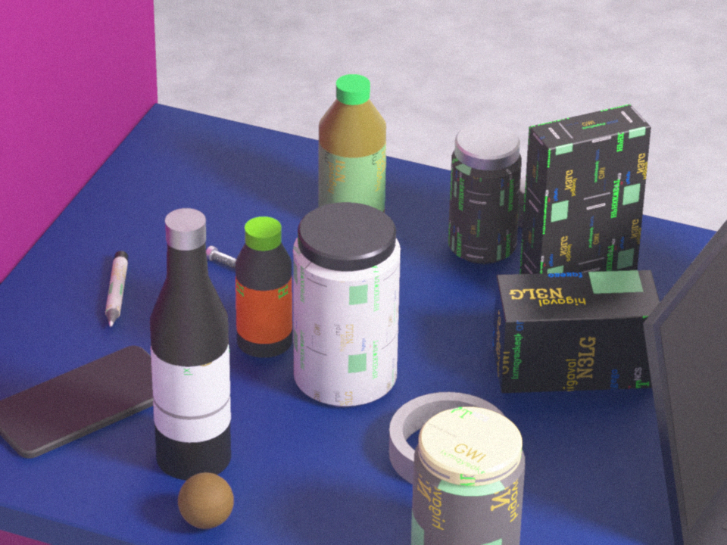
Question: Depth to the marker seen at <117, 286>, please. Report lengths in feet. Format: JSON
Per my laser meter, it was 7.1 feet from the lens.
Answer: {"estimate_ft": 7.1}

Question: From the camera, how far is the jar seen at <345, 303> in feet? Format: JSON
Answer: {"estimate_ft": 6.5}

